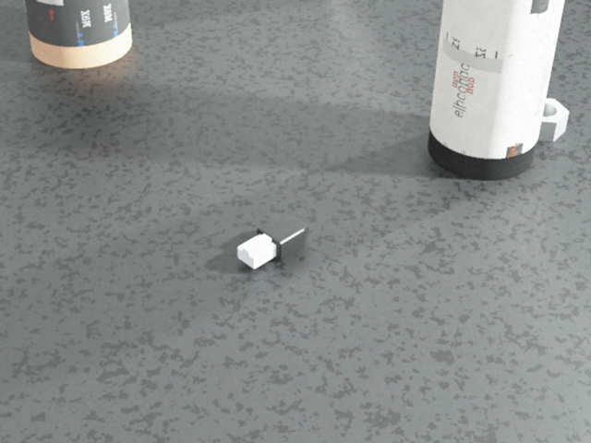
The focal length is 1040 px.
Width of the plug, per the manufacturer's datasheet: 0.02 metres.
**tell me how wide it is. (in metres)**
0.02 metres

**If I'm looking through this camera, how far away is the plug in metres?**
Roughly 0.513 metres

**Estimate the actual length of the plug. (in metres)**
Roughly 0.038 metres

